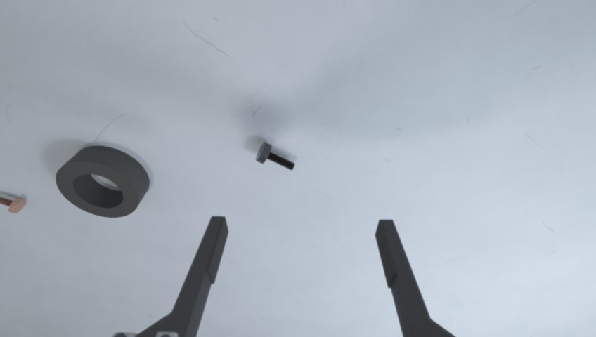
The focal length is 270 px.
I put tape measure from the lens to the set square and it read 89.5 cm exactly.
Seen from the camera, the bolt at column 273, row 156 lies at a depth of 18.7 cm.
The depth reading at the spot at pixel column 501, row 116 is 18.1 cm.
